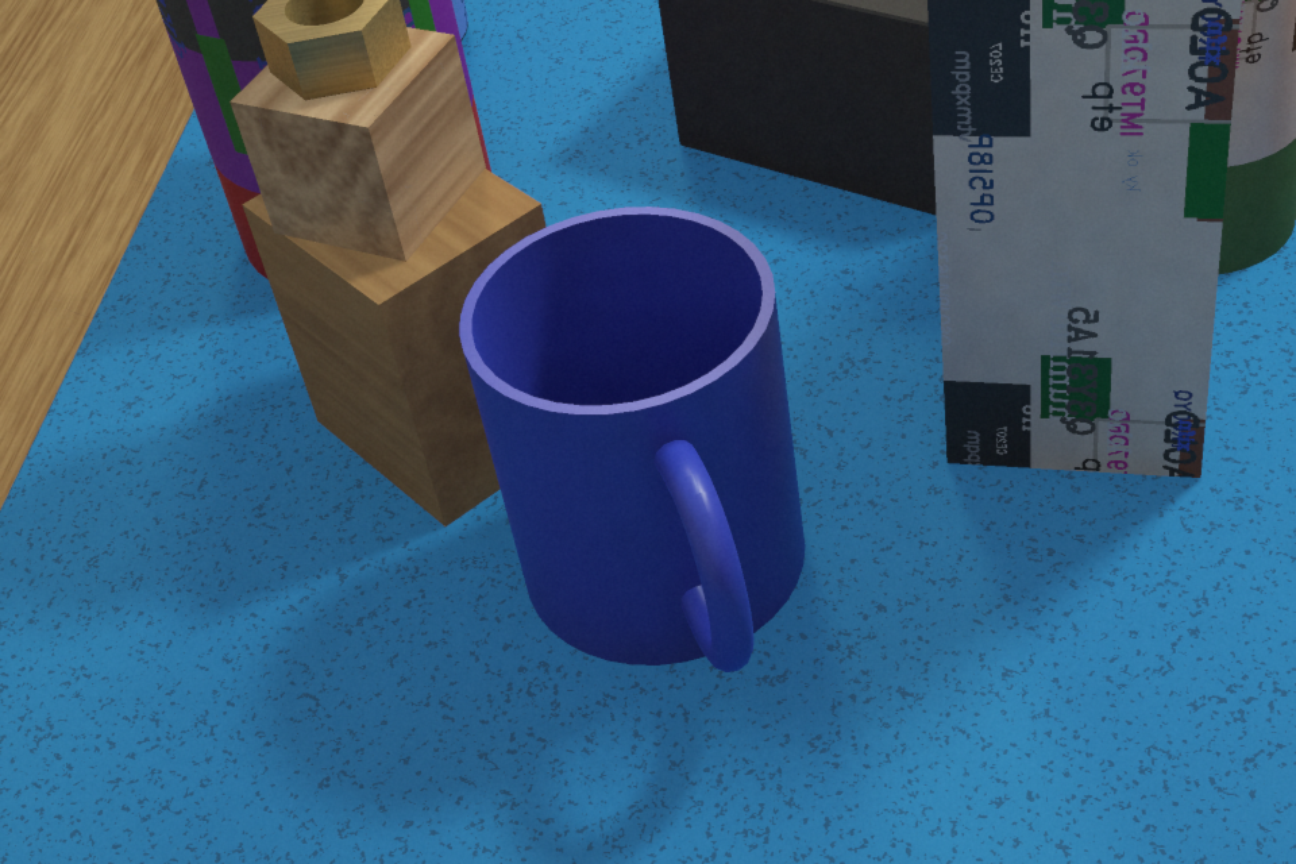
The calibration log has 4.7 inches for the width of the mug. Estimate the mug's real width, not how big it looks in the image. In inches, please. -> 4.7 inches
